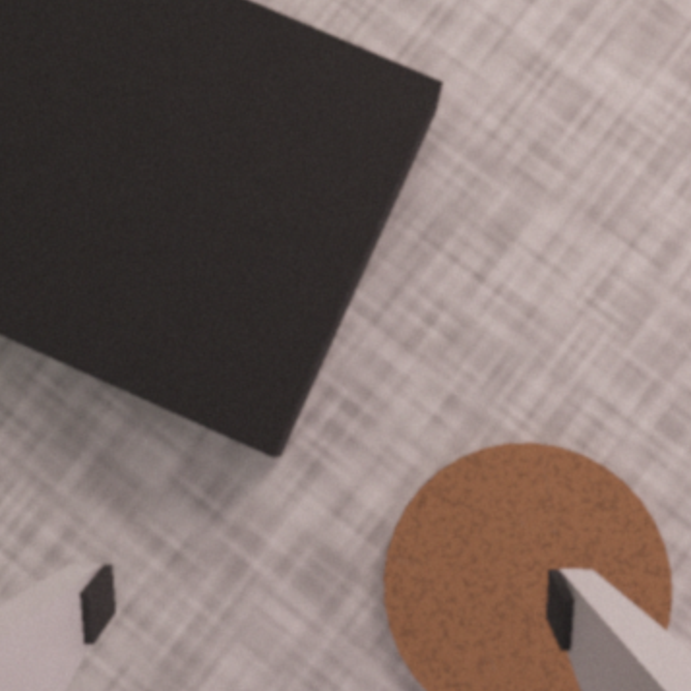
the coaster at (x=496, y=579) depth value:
23 centimeters
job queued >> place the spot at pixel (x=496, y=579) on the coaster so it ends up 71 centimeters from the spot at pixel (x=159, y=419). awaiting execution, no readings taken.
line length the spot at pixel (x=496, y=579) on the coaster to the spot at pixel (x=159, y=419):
12 centimeters
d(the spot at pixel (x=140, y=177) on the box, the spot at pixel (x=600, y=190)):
16 centimeters
